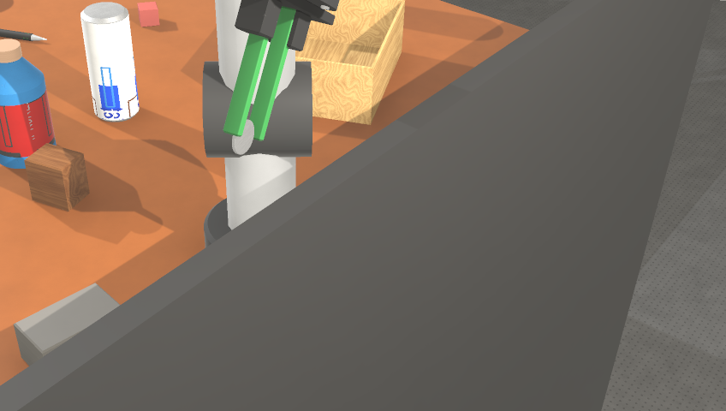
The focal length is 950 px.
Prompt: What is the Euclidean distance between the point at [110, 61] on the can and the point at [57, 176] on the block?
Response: 183 mm.

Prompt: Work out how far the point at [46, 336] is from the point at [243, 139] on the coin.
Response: 358 mm.

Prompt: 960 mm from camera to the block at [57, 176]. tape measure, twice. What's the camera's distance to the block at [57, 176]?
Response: 960 mm.

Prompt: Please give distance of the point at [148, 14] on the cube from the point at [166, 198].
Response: 426 mm.

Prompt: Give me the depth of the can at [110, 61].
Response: 1081 mm.

